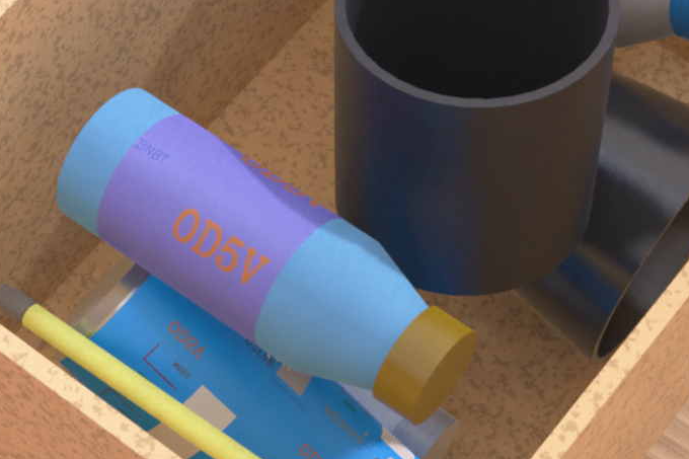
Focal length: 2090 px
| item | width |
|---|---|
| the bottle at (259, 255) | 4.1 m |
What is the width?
I think there's been a mix-up: it looks like 4.1cm, not 4.1 m.

